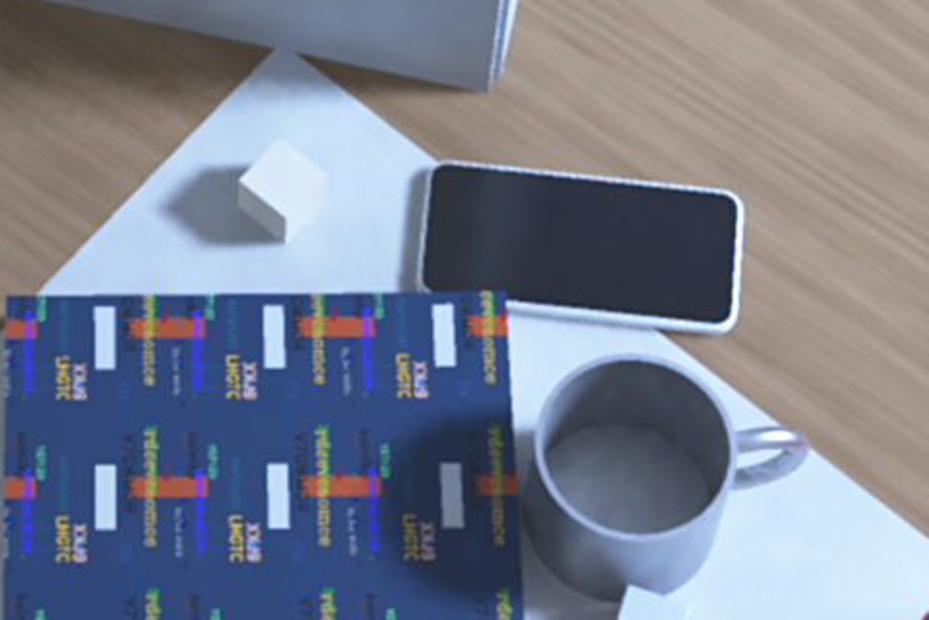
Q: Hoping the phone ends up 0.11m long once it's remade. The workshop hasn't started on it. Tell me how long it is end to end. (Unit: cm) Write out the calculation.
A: Depth ≈ 191.2 cm
Edges: (420, 230), (737, 264)
Span in the image = √((737 - 420)² + (264 - 230)²) = 319 px
Focal length ≈ 4140 px
Physical span = depth · span in the image / focal length = 191.2 · 319 / 4140 = 14.7 cm
